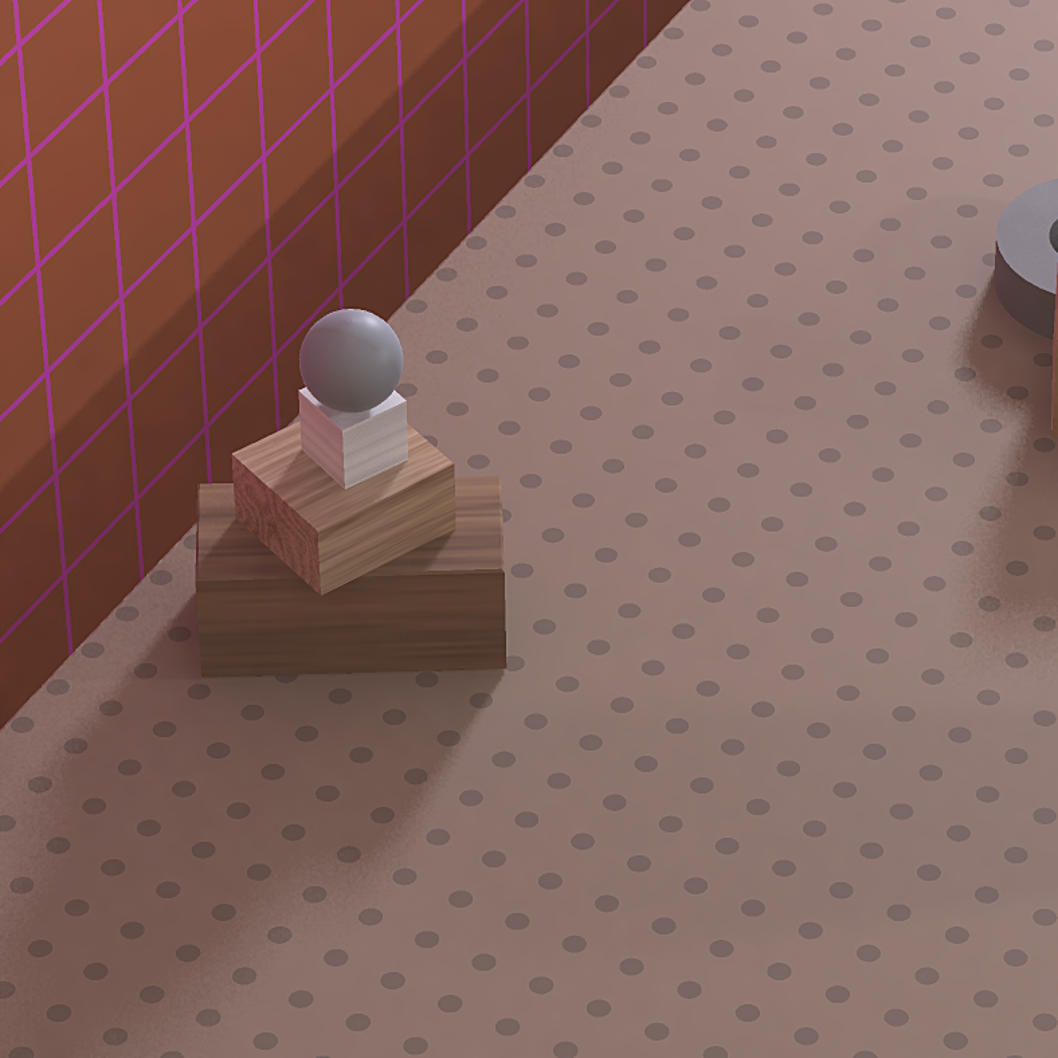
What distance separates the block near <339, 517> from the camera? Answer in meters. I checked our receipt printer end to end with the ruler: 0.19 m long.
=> Roughly 1.77 m.
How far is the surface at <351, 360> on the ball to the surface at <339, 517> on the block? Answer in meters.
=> About 0.05 m, straight-line.
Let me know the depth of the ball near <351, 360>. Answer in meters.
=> Looks like 1.75 m.
